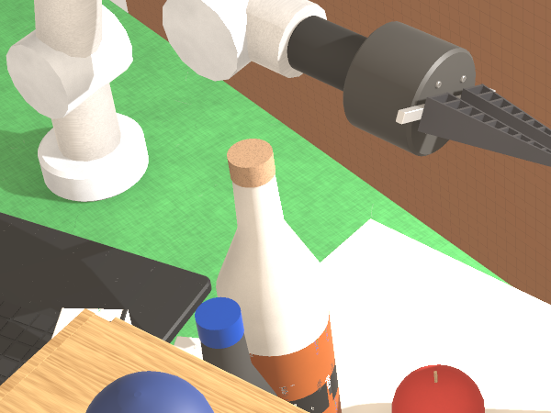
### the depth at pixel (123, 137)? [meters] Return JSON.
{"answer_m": 1.479}

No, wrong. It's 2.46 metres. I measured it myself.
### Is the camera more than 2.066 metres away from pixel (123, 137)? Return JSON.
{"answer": true}

